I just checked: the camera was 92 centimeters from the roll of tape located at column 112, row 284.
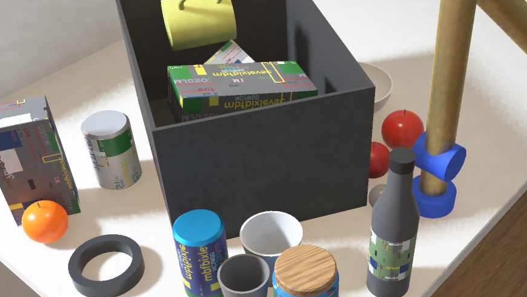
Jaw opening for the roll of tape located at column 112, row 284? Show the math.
Distance from the camera = 92.0 cm (as stated)
Edge pixels: (71, 278), (141, 255)
Span in pixels = √((141 − 71)² + (278 − 255)²) = 74 px
Focal length ≈ 660 px
Real span = distance from the camera × span in pixels ÷ focal length = 92.0 × 74 ÷ 660 = 10.3 cm
